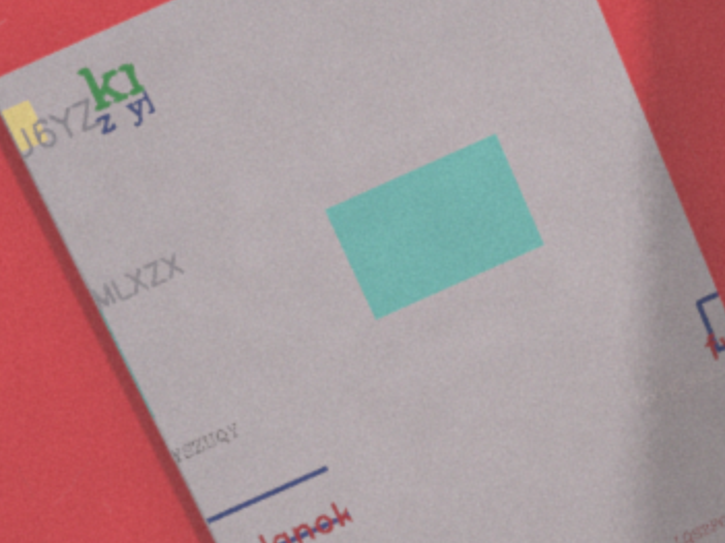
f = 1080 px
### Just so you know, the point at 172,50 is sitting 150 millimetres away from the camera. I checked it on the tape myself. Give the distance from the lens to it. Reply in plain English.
The scene depth at the point at 172,50 is 150 millimetres.

